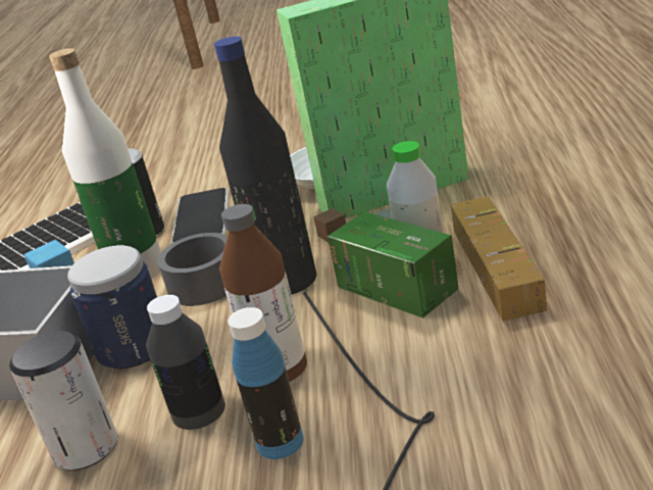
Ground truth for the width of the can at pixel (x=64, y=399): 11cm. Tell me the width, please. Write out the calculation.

Actual size ≈ 11.0 cm (given)
No estimate is needed, so the answer is 11.0 cm.
